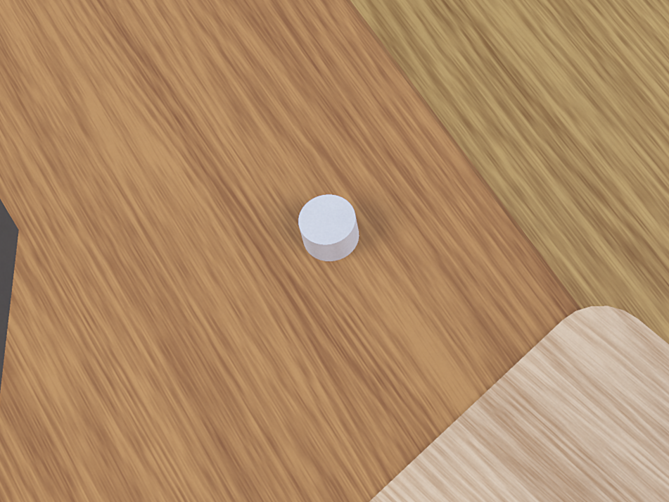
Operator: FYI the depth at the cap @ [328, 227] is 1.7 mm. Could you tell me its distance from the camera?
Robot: That 1.7 mm doesn't fit this picture. I'd estimate 516 mm.
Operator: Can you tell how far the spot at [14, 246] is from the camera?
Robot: Approximately 378 mm.
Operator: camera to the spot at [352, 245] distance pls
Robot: That's 521 mm.
